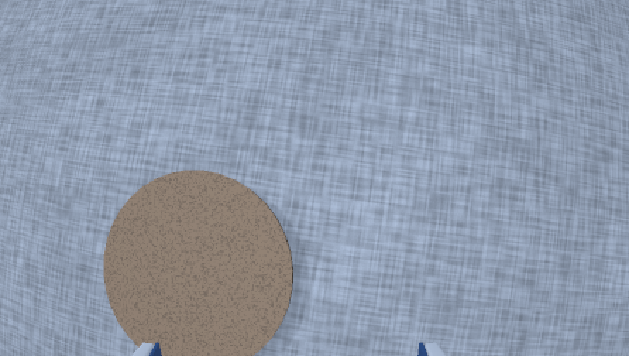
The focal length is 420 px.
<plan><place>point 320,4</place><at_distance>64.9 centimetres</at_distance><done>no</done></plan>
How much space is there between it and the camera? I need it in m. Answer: 0.201m
